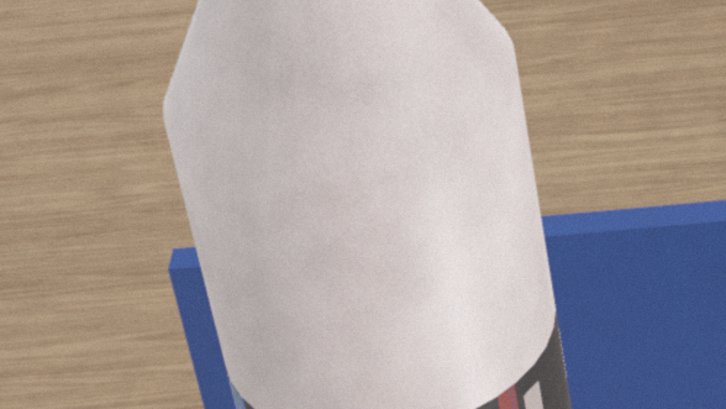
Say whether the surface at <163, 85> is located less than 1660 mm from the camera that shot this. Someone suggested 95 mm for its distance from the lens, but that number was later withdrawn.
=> no
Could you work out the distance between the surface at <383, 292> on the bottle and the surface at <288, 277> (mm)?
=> about 23 mm
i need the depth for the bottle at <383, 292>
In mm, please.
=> about 655 mm
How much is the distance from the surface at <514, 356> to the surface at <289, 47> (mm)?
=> about 106 mm
